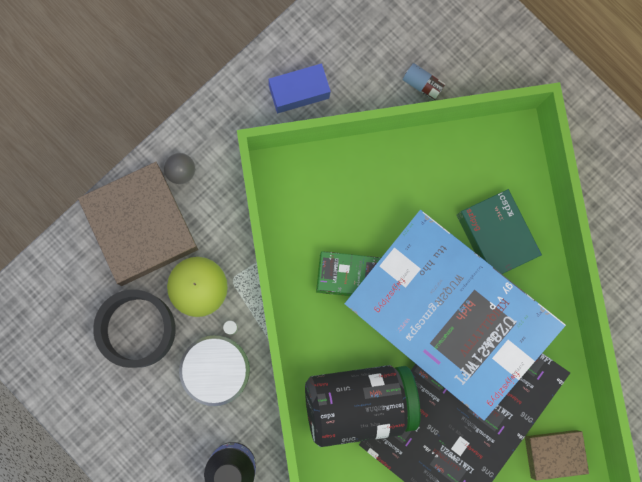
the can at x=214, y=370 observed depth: 108.8 centimetres
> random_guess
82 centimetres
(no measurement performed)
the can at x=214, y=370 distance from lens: 108.8 centimetres
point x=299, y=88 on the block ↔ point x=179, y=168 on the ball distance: 18.3 centimetres
